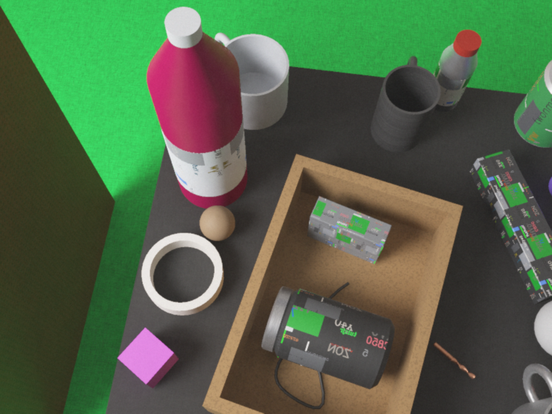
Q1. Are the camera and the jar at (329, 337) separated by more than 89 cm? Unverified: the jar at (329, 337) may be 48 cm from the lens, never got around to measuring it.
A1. no

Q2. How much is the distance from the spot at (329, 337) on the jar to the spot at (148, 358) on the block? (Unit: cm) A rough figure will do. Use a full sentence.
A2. The 3D distance between the spot at (329, 337) on the jar and the spot at (148, 358) on the block comes to 20 cm.

